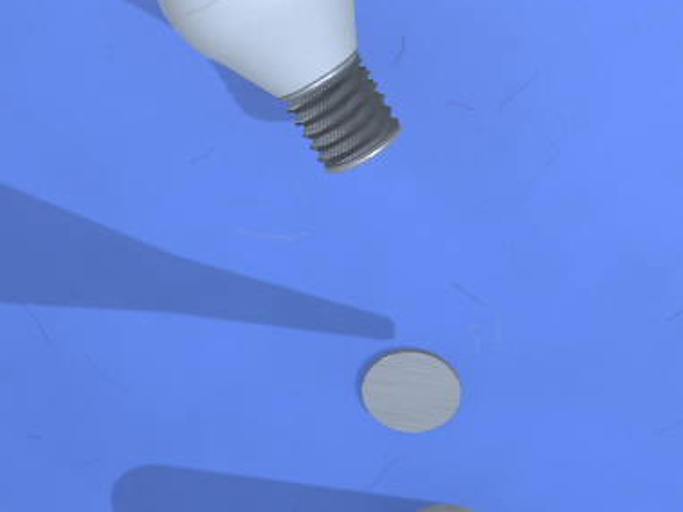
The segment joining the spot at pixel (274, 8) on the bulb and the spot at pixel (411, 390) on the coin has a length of 10.2 cm.
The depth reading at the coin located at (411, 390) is 19.1 cm.
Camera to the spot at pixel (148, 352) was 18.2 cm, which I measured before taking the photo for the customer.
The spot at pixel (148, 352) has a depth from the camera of 18.2 cm.
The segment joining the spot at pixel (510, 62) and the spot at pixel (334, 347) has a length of 7.2 cm.
